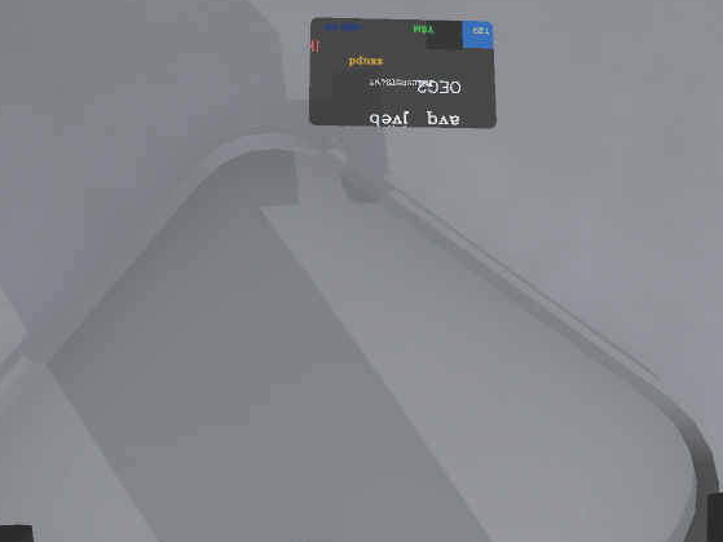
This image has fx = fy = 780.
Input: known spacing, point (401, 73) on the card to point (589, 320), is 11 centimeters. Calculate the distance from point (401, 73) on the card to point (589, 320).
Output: 11 centimeters
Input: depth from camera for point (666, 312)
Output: ~27.1 centimeters
